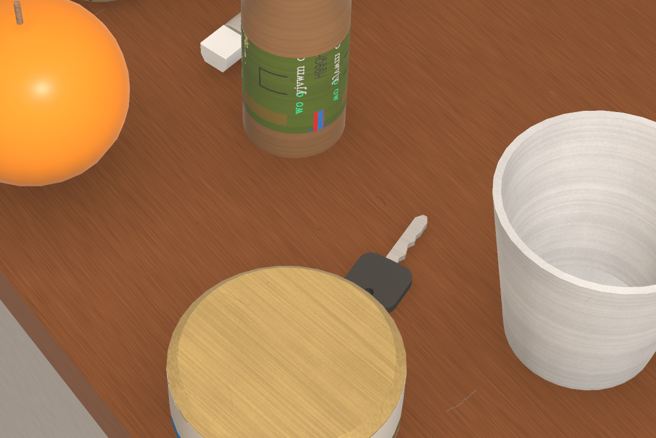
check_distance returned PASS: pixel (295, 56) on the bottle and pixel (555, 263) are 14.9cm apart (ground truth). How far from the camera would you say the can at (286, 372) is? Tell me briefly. Depth: 61cm.
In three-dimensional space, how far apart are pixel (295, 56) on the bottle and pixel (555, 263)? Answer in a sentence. I get 14.9cm.
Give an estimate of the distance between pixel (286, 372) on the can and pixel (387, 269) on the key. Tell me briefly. 9.9cm
